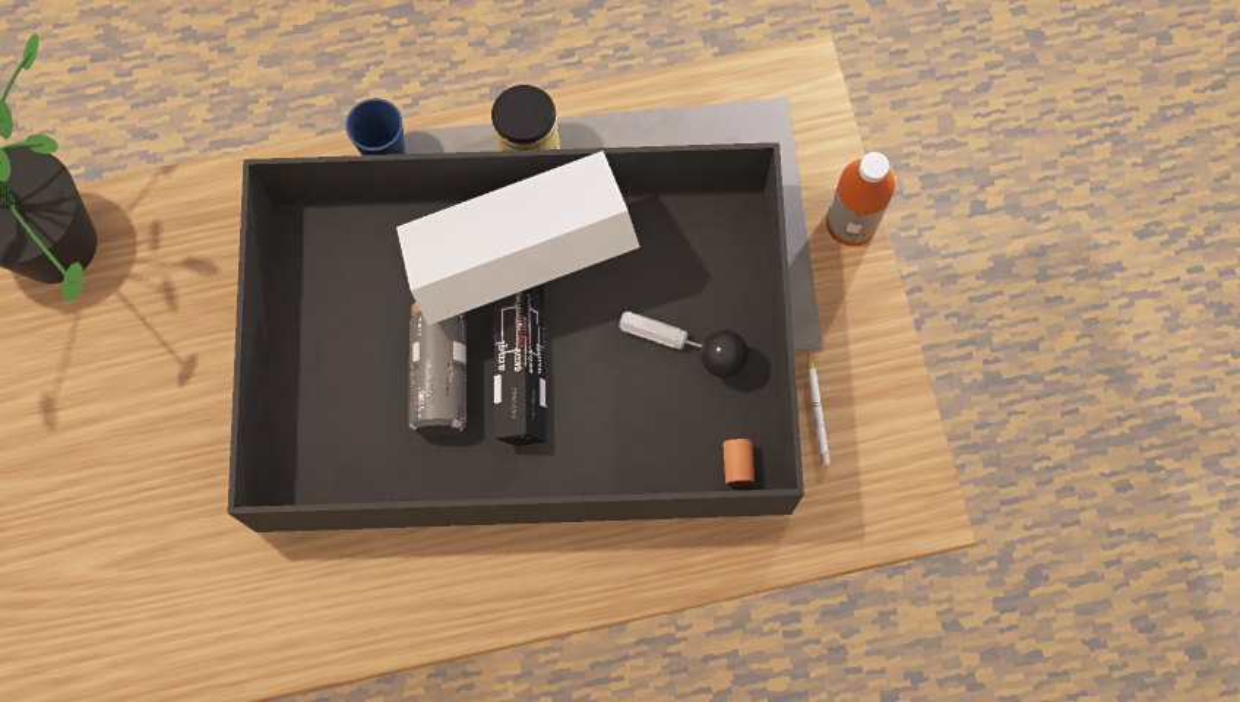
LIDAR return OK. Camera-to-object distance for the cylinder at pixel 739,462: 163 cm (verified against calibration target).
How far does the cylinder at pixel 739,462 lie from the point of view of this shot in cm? 163 cm
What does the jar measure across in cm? 6 cm
